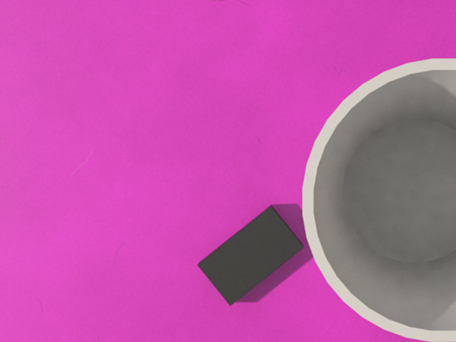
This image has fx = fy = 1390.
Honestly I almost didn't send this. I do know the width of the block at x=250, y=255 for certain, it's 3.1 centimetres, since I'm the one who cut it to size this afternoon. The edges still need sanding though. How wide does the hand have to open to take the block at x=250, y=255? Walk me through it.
True size ~ 3.1 cm (from the question)
Answer: 3.1 cm
